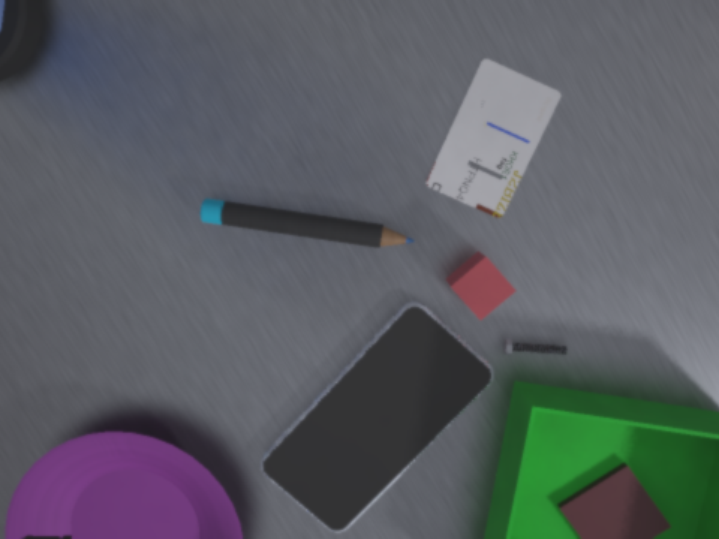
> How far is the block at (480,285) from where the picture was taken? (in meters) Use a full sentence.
Seen from the camera, the block at (480,285) lies at a depth of 0.361 m.
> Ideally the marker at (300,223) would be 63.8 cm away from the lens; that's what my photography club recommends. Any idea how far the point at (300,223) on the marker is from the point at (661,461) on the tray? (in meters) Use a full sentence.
Taking depth into account, the point at (300,223) on the marker and the point at (661,461) on the tray are 0.289 m apart.
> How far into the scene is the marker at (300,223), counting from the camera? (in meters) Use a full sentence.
Along the camera's viewing axis, the marker at (300,223) is 0.371 m out.
